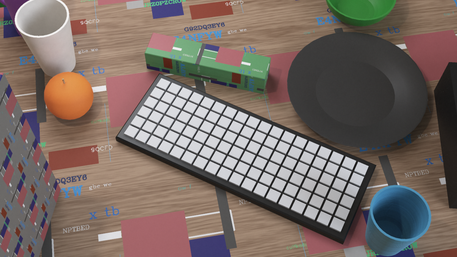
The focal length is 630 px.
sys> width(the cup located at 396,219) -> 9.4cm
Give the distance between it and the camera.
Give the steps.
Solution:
Real span ≈ 9.4 cm, as given
Edges: (365, 237), (423, 197)
Span in pixels = √((423 − 365)² + (237 − 197)²) = 70 px
Distance = focal length × real span ÷ span in pixels = 630 × 9.4 ÷ 70 = 84.6 cm
